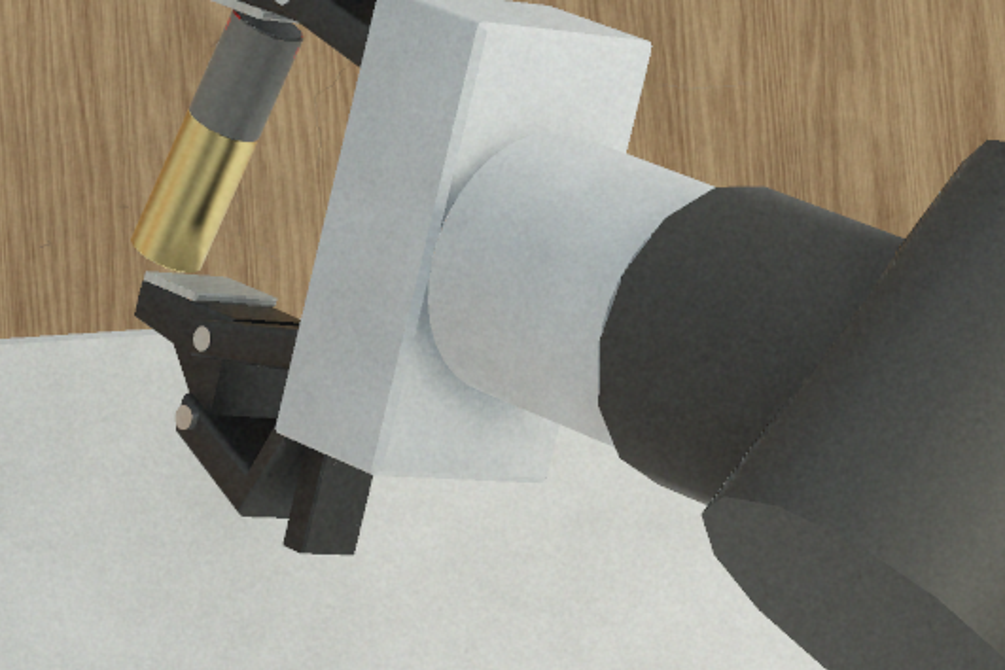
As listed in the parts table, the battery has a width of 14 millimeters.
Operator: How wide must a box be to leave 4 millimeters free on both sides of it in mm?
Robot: 22 millimeters
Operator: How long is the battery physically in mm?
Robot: 53 millimeters
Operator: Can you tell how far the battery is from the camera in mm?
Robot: 1219 millimeters
